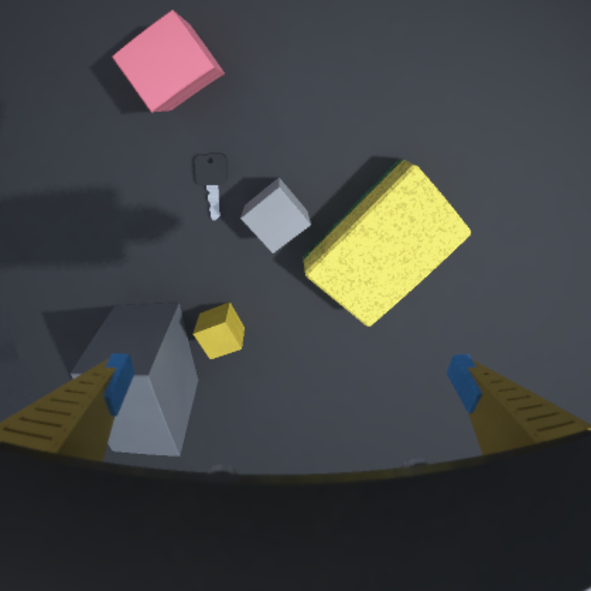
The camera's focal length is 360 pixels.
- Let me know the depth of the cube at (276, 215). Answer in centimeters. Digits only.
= 22.5
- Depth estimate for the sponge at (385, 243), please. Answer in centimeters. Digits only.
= 24
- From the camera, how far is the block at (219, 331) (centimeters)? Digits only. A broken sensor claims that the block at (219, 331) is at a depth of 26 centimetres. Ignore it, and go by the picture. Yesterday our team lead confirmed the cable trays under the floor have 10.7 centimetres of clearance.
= 27.1
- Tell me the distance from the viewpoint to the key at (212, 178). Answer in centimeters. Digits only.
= 23.9
